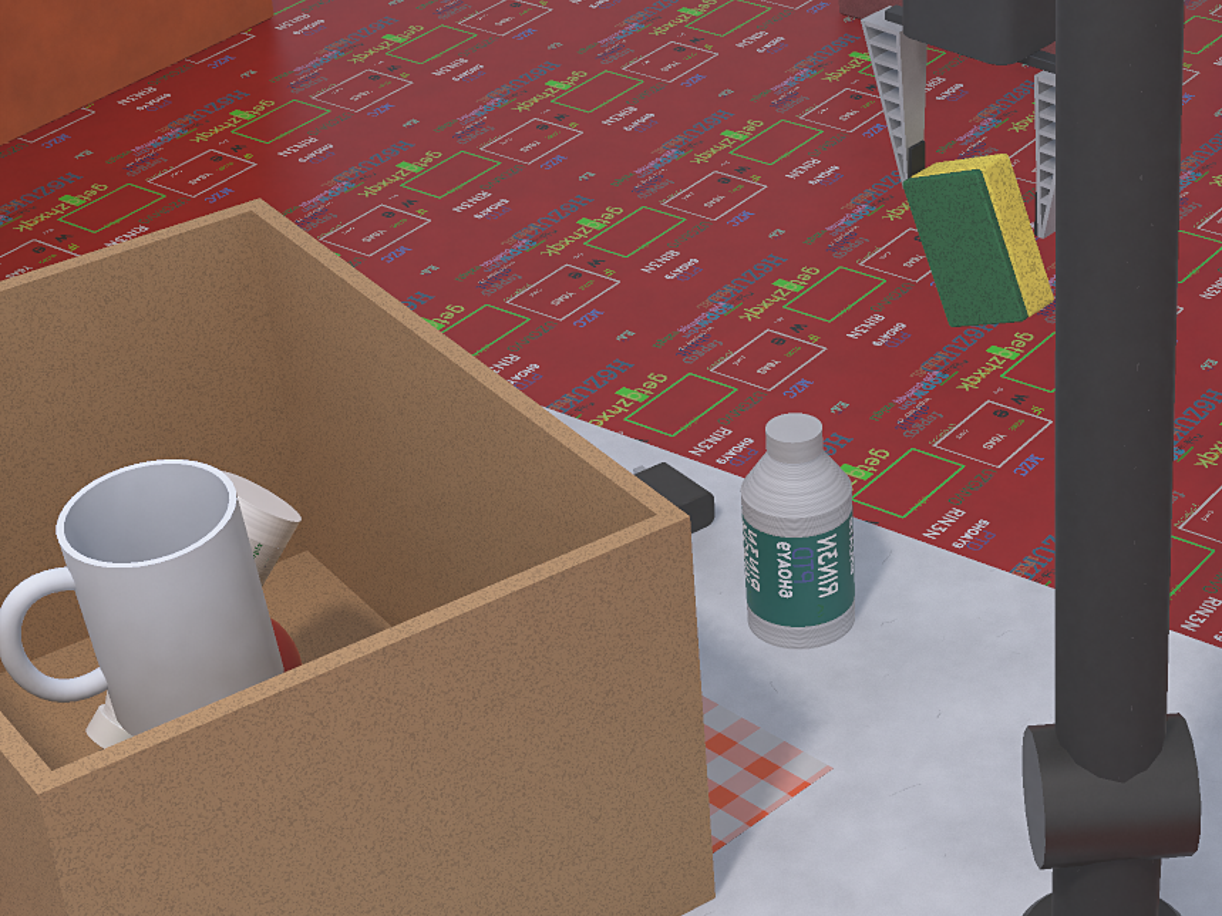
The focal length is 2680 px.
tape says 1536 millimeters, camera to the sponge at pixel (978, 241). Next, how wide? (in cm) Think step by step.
Depth = 153.6 cm, as given
Edge pixels: (927, 258), (1030, 225)
Apparent size = sqrt((1030 - 927)^2 + (258 - 225)^2) = 108 px
Real size = depth * apparent size / focal length = 153.6 * 108 / 2680 = 6.2 cm
